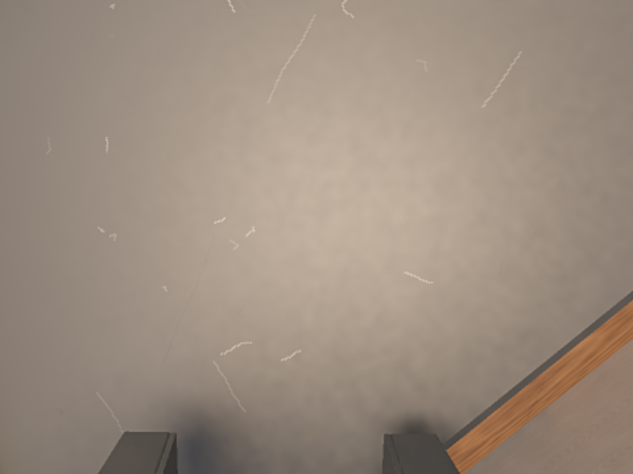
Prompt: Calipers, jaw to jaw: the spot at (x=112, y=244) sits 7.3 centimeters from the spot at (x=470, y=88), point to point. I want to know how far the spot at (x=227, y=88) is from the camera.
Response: 11.7 centimeters

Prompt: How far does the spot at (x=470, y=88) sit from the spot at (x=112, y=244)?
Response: 7.3 centimeters

